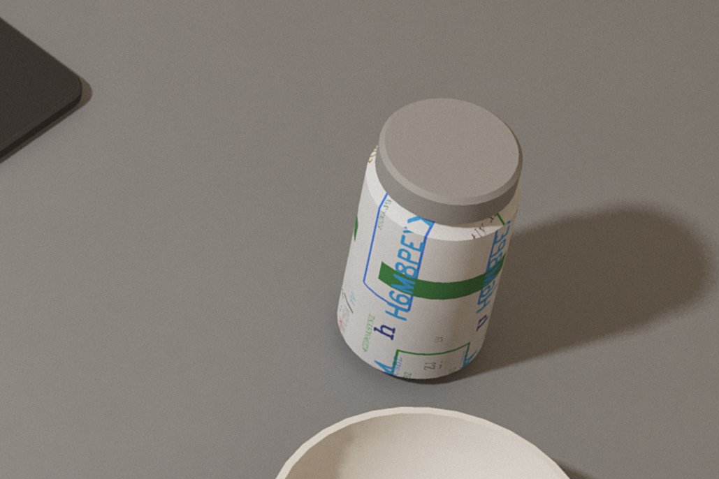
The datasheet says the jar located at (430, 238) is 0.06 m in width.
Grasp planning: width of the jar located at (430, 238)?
0.06 m wide.
